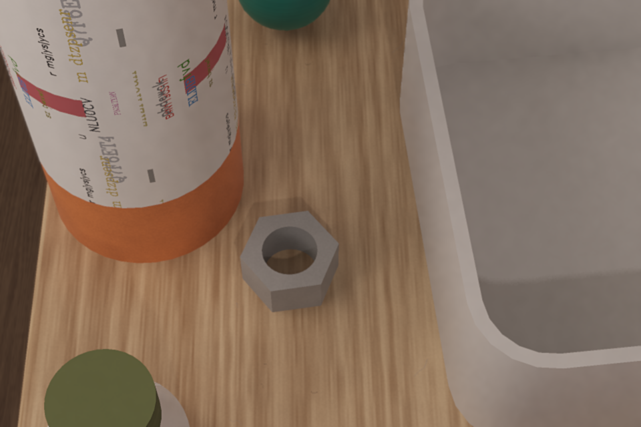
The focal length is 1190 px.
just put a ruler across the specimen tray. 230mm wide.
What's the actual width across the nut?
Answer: About 36mm across.
